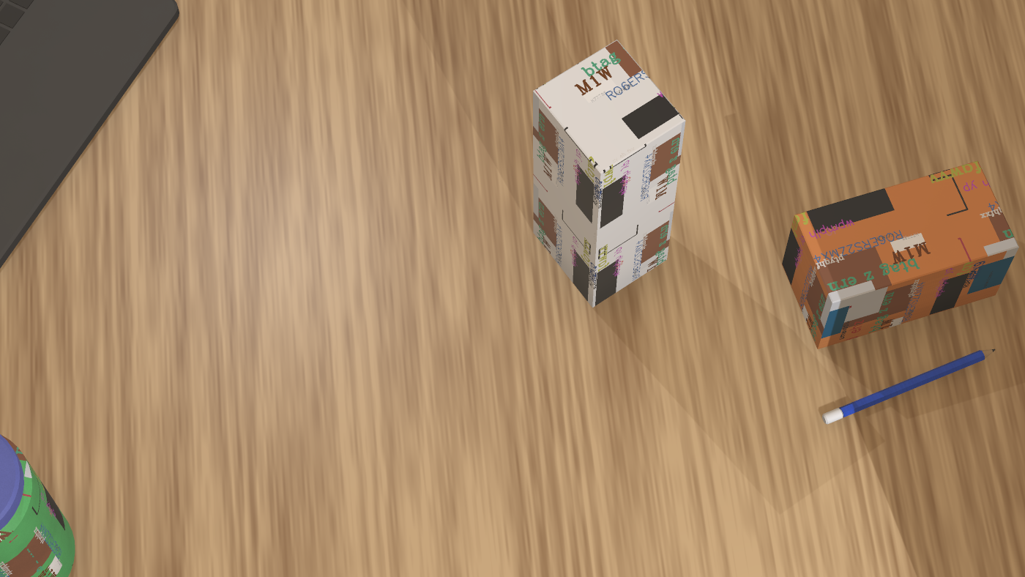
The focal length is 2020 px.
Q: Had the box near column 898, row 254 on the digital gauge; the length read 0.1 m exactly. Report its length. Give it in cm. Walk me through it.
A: True span = 10.0 cm (given)
Answer: 10.0 cm
